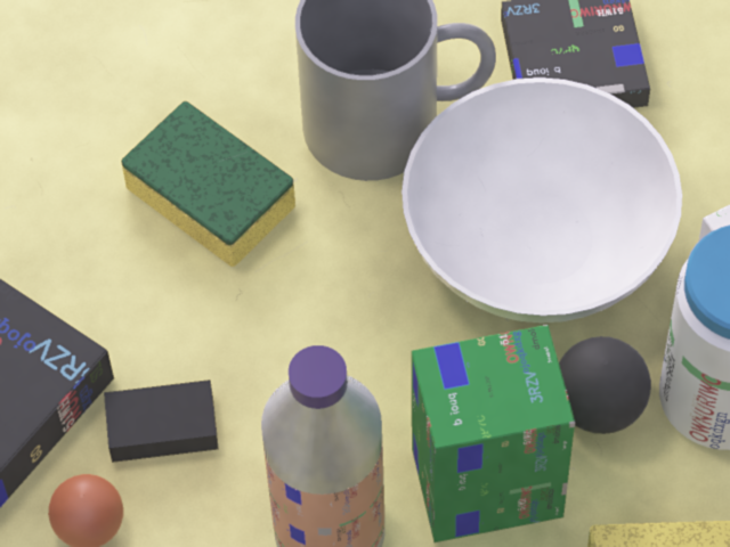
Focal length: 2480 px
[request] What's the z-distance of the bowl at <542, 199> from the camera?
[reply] It's roughly 1.53 m from the lens.
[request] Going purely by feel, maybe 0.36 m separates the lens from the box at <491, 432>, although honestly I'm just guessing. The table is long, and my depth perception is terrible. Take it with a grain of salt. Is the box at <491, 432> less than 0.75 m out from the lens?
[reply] no
